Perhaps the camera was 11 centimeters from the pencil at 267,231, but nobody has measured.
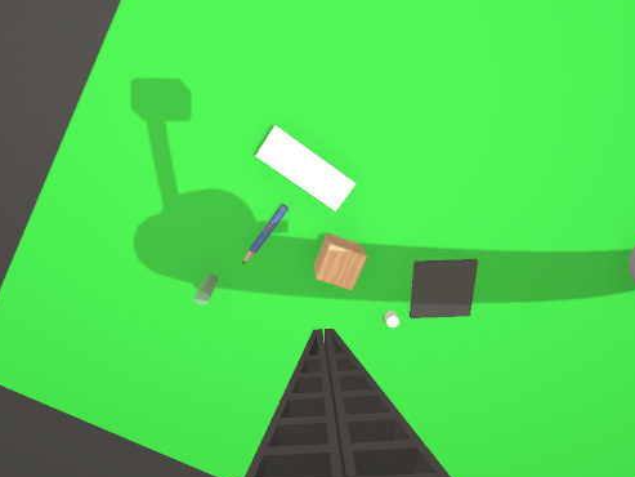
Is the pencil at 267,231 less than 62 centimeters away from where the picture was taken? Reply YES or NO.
YES

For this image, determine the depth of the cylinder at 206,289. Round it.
40 centimeters

